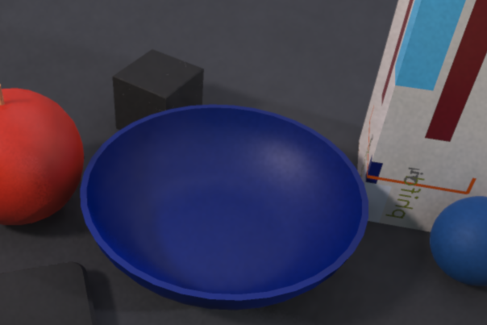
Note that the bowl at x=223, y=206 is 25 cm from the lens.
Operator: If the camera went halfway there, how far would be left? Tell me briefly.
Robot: That would be 12.5 cm.
